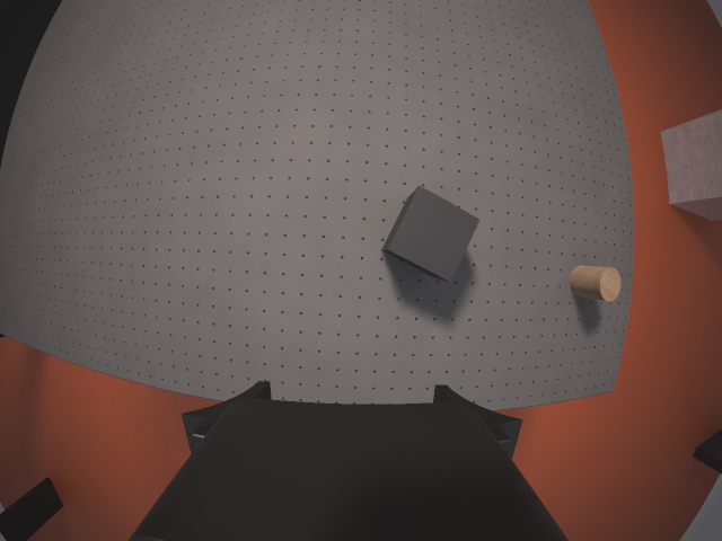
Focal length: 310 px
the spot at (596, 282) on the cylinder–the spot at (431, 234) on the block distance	16.5 cm
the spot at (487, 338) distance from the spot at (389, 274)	10.9 cm
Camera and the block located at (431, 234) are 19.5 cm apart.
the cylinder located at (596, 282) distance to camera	20.8 cm
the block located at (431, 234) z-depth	19.5 cm
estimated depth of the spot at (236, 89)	23.1 cm
